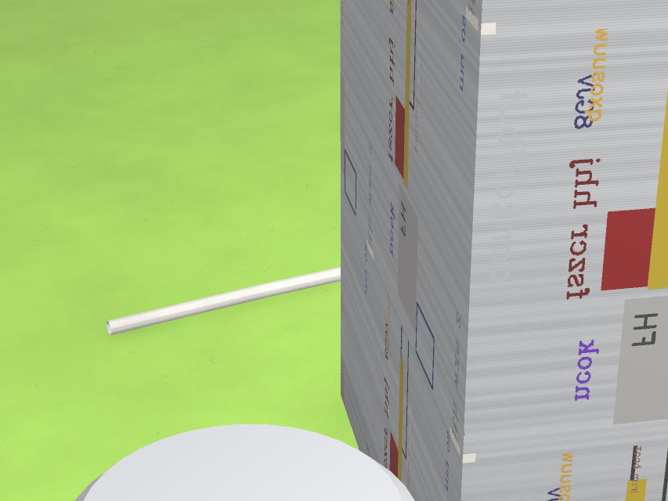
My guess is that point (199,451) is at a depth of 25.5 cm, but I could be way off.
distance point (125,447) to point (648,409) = 21.7 cm
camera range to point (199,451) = 32.2 cm
